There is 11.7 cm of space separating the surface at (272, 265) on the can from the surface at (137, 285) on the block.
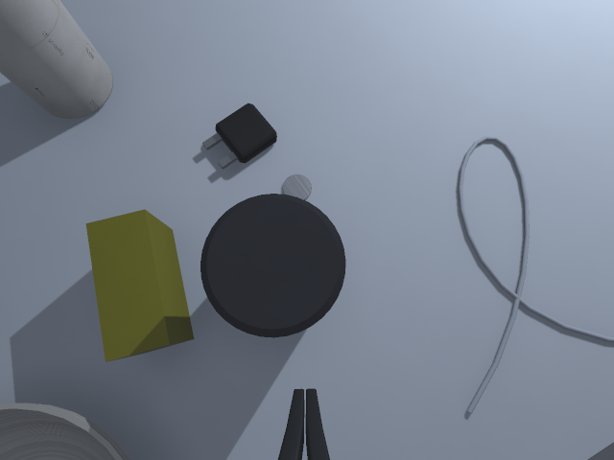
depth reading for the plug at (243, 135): 34 cm
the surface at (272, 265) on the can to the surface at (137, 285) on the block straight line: 11.7 cm
